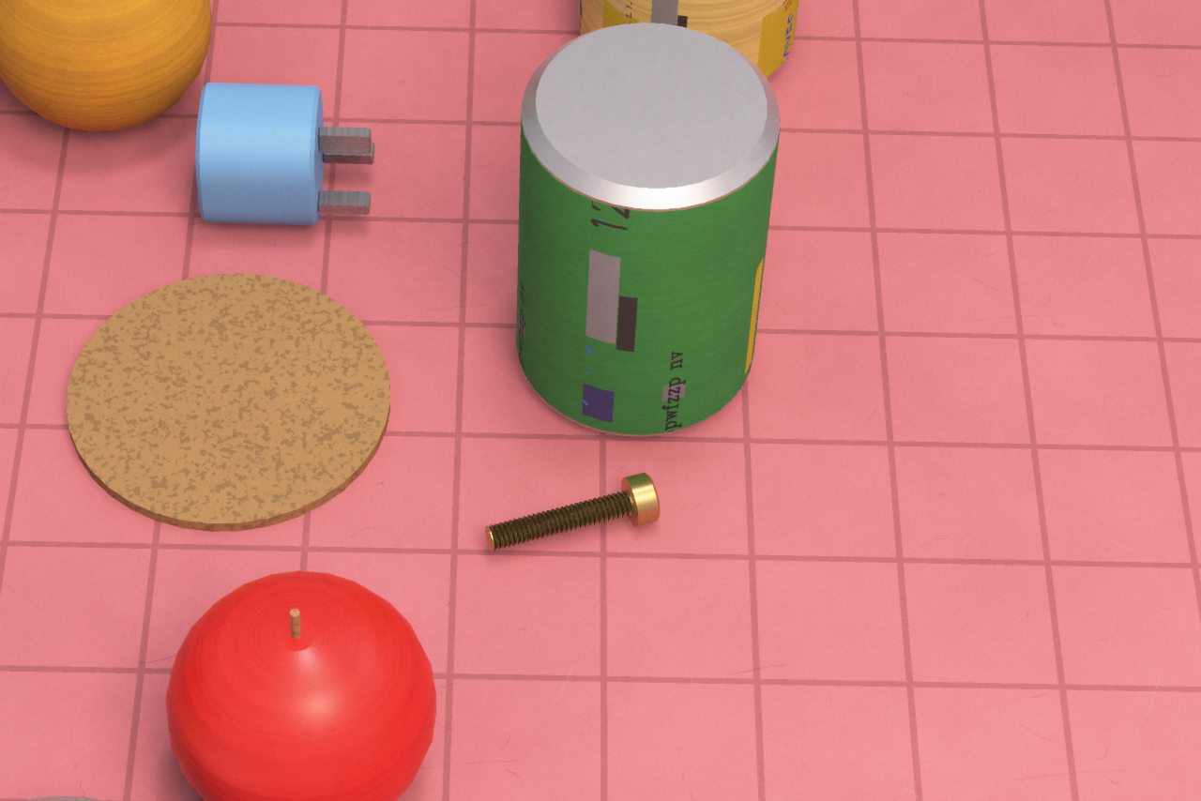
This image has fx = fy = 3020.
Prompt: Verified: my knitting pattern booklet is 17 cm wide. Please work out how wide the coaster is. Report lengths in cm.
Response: 9.8 centimeters or so.

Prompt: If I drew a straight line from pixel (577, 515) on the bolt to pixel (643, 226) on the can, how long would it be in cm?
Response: Straight line: 9.7 centimeters.

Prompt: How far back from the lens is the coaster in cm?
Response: 92 centimeters or so.

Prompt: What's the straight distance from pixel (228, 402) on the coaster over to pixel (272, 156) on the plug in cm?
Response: Looks like 8 centimeters.

